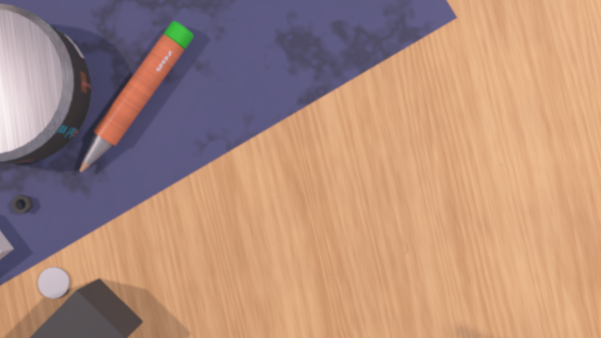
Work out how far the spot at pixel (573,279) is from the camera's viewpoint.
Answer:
I'd estimate 32 cm.
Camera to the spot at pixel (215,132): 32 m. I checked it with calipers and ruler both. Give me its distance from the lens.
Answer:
About 31.7 cm, going by the photo. Is 32 m a typo?
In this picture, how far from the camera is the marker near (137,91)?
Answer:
It's roughly 30.2 cm from the lens.
